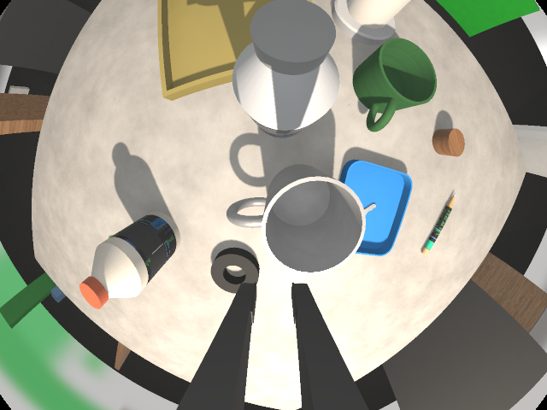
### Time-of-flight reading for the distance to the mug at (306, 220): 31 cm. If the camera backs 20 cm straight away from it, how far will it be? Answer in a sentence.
That comes to 51 cm.

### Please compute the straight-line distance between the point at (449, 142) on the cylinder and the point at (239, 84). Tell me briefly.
32.1 cm

